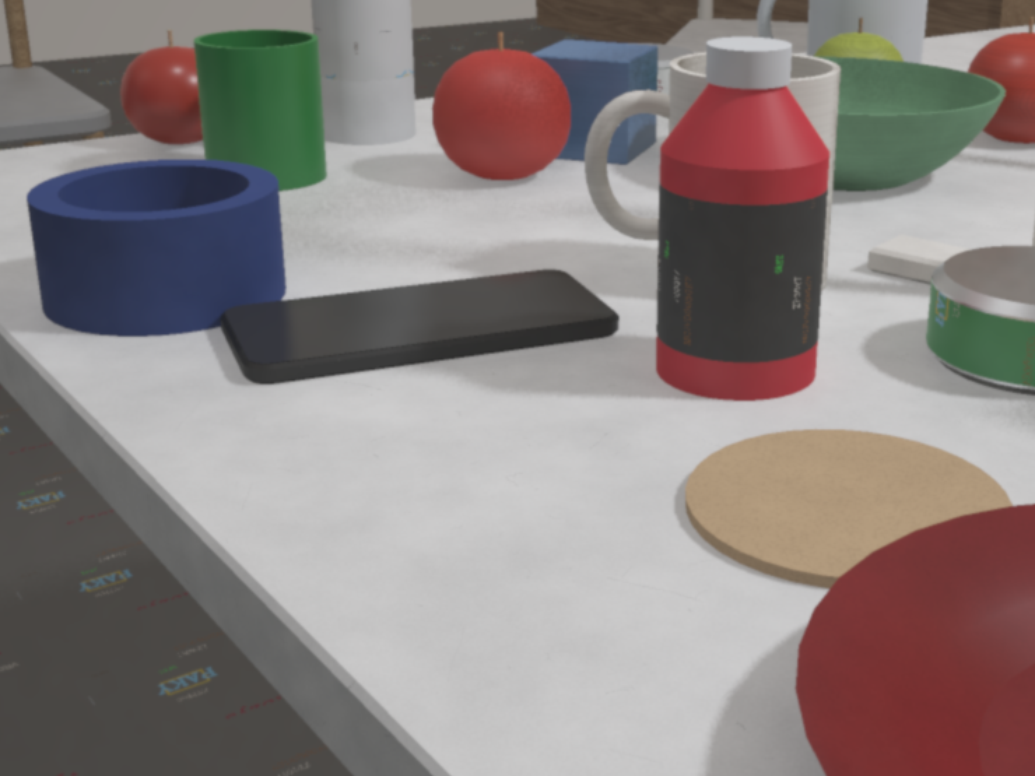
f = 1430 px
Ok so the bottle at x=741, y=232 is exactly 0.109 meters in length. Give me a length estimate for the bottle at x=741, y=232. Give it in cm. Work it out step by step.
Actual span = 10.9 cm (from the question)
No estimate is needed, so the answer is 10.9 cm.
